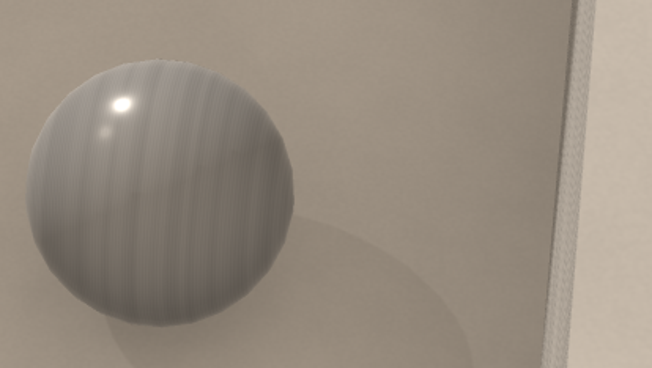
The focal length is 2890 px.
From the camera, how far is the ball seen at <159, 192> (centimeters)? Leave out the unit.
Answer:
40.9
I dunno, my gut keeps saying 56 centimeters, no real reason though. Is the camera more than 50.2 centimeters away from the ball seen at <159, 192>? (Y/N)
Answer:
N
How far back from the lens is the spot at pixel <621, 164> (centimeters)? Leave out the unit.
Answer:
30.9
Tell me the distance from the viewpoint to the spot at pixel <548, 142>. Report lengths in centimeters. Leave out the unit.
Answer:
46.1
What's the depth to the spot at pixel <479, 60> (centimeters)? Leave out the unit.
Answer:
47.2
